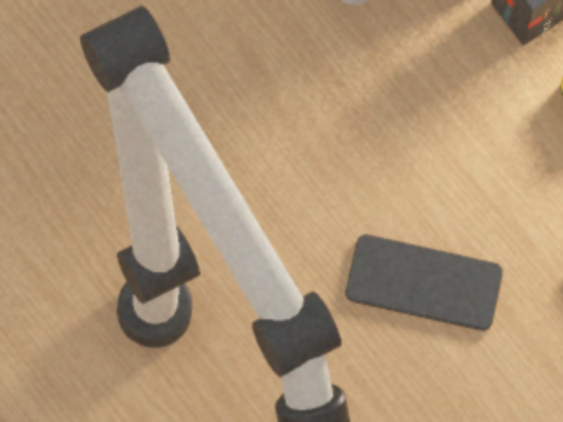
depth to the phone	4.59 metres
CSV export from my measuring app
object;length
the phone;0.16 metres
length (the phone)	0.16 metres
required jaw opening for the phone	0.08 metres
